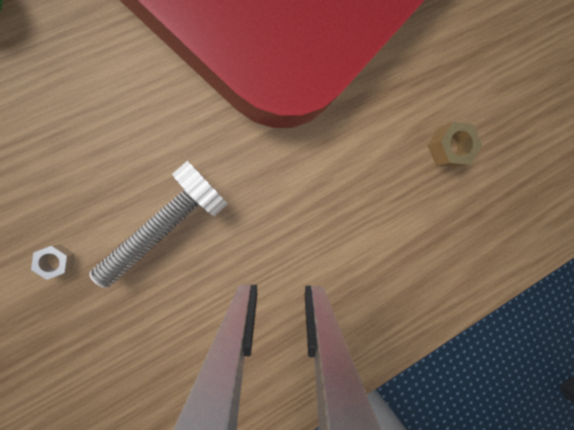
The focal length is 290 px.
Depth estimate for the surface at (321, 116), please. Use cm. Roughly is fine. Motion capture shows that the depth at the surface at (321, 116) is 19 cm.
19 cm
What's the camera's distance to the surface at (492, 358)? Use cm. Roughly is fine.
~84 cm
